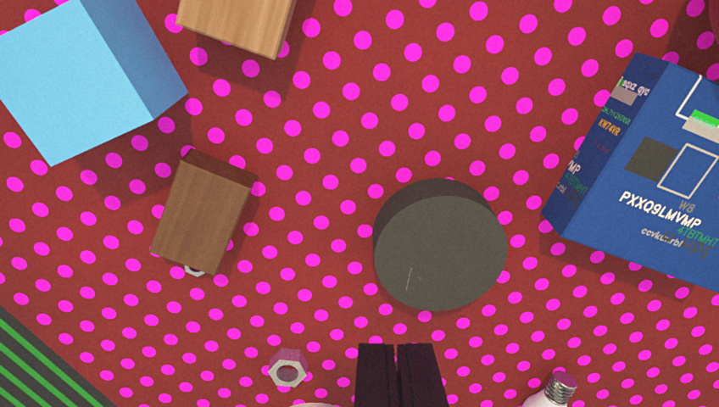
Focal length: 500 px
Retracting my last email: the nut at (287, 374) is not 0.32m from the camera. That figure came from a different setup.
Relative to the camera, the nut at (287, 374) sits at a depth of 0.245m.
